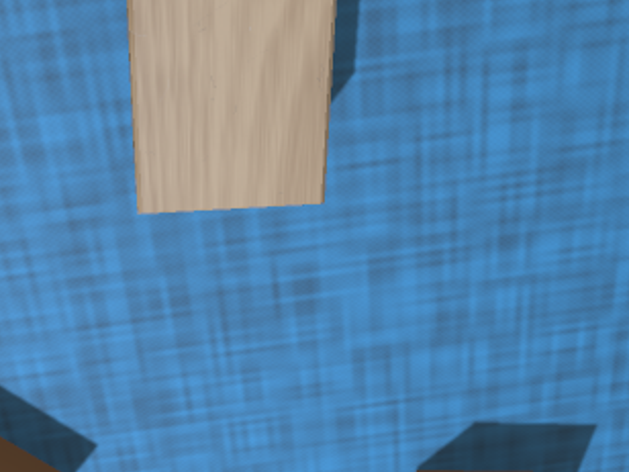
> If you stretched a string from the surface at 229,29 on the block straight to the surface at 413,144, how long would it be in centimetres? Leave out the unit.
6.8
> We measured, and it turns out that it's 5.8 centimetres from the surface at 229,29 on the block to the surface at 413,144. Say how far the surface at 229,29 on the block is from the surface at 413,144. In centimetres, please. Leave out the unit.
5.8
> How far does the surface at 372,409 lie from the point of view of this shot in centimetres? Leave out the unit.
27.5
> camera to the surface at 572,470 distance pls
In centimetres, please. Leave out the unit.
29.7
